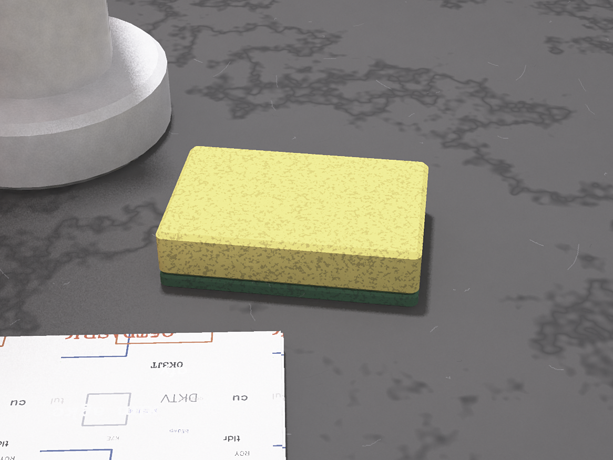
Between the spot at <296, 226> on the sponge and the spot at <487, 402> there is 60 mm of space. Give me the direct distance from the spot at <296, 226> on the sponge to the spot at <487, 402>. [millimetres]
60
